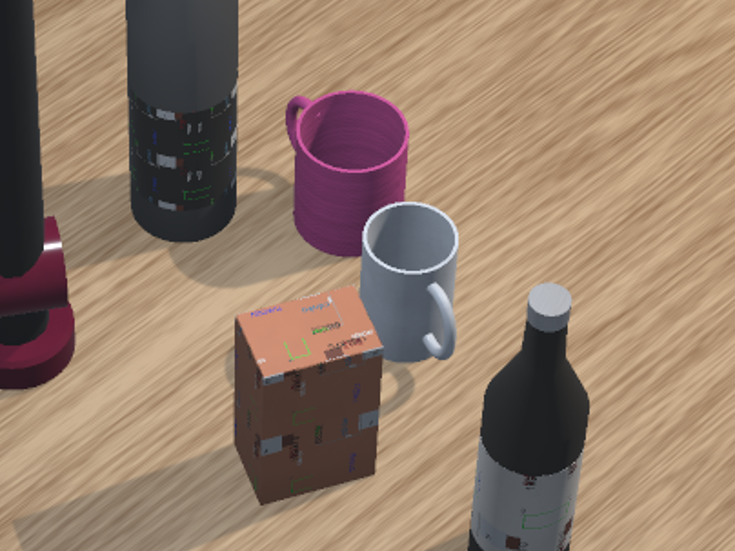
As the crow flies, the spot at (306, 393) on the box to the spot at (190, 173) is 0.28 m.
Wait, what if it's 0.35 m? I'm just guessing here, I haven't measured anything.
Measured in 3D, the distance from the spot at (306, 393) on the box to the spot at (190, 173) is 0.28 m.
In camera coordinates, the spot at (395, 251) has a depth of 2.51 m.
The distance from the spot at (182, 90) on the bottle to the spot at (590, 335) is 0.39 m.
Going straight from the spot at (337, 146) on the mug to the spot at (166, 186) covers 0.16 m.
